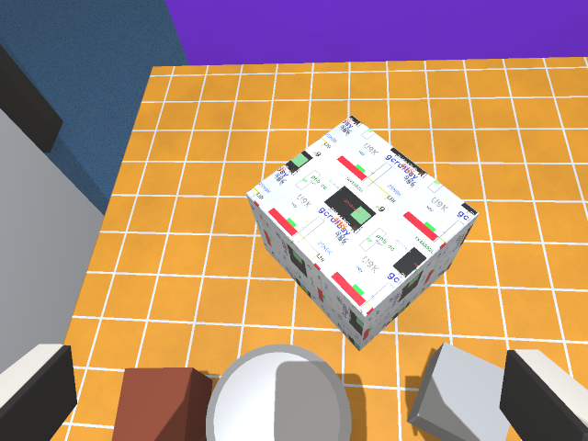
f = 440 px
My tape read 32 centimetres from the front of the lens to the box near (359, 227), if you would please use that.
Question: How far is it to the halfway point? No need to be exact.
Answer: It works out to 16 centimetres.

